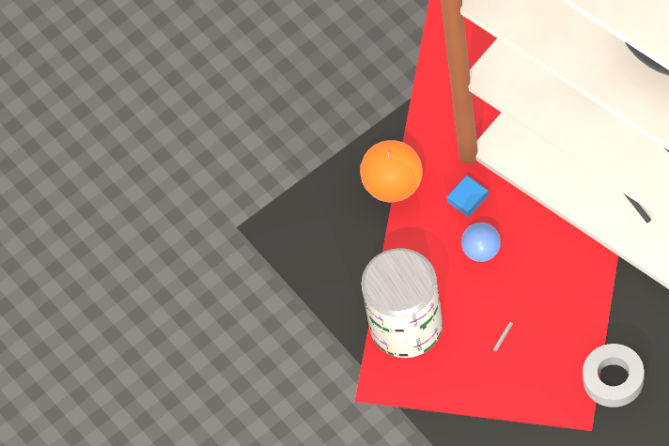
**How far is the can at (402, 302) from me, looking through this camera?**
Roughly 2.96 metres

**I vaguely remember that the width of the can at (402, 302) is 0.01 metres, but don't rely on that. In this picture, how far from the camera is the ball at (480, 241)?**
Roughly 3.06 metres

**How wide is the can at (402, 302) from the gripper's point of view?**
Roughly 0.07 metres

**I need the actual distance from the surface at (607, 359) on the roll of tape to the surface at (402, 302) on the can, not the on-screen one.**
Roughly 0.22 metres

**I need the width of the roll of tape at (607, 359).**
Roughly 0.06 metres

